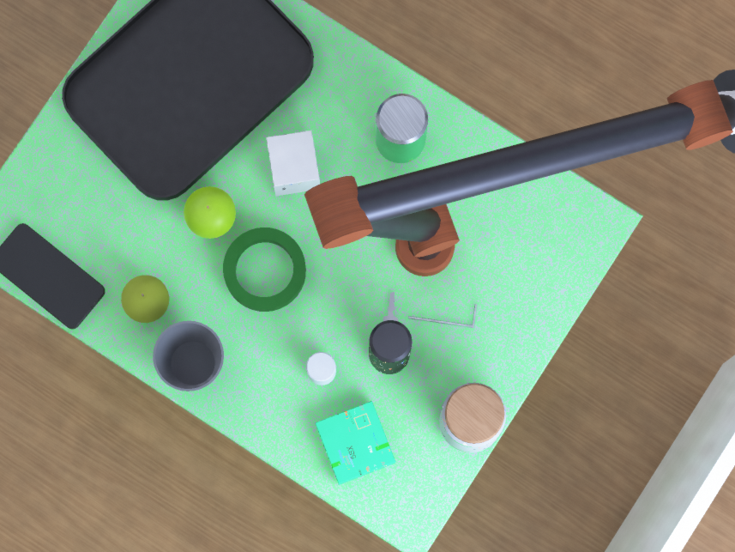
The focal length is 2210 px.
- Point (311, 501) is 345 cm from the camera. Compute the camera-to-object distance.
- 345 cm
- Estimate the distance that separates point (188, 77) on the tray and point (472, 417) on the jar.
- 60 cm
